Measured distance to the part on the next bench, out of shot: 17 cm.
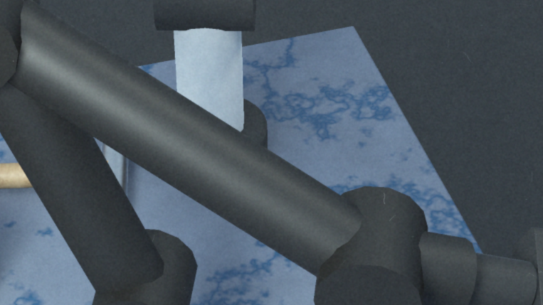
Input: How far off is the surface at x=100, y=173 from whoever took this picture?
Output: about 135 cm
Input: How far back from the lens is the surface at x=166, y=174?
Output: about 128 cm
